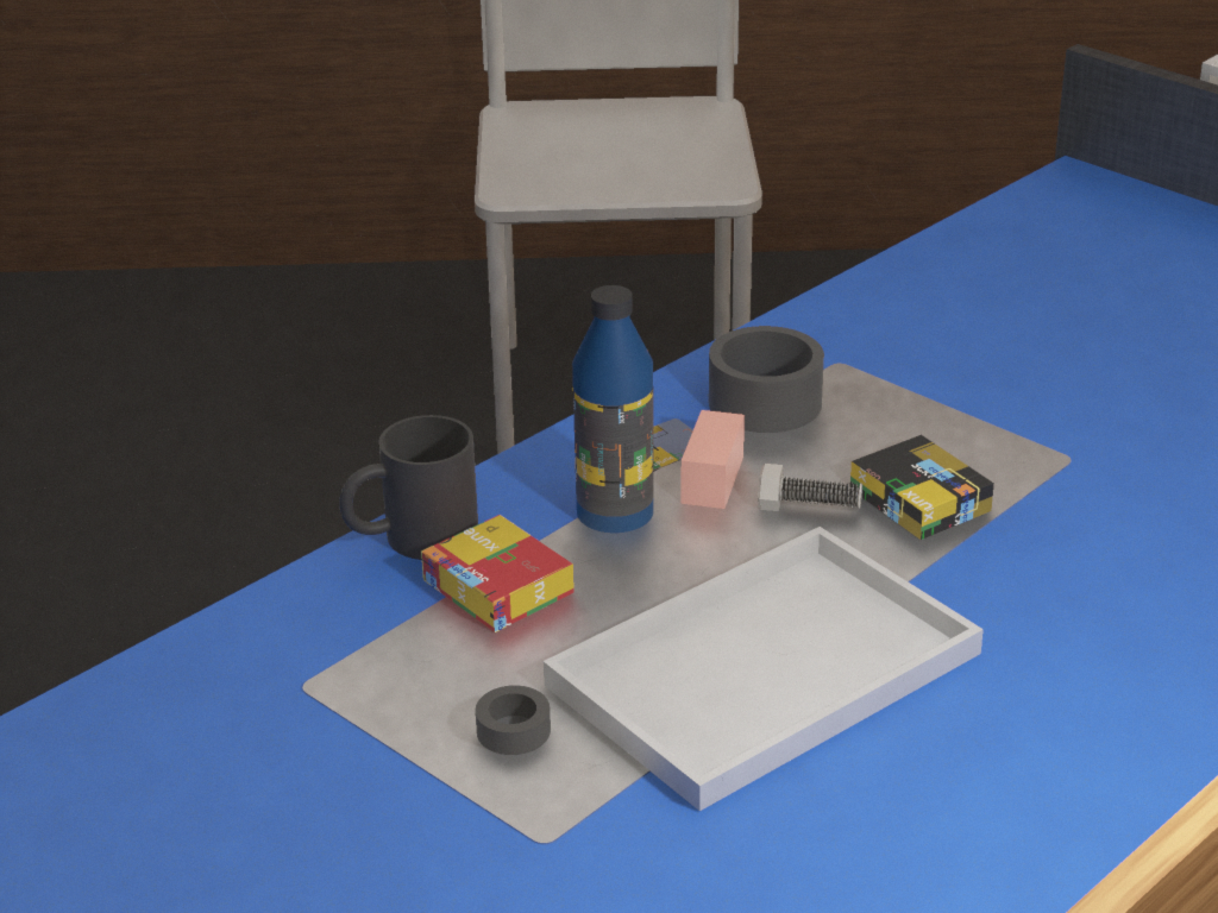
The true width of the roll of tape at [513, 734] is 0.05 m.
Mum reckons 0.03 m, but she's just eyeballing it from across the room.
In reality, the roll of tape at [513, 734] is 0.05 m wide.
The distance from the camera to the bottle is 1.54 m.
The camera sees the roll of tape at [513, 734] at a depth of 1.37 m.
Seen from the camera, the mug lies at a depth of 1.54 m.
